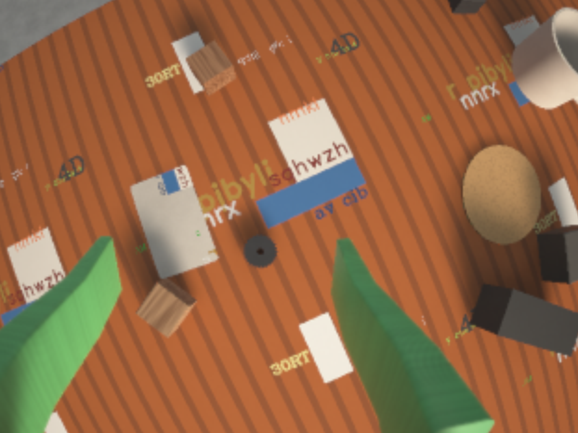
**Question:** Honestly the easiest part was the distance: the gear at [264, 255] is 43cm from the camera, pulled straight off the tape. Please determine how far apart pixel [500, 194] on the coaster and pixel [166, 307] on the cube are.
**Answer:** 41.4cm

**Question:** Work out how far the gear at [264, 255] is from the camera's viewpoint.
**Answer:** 43cm

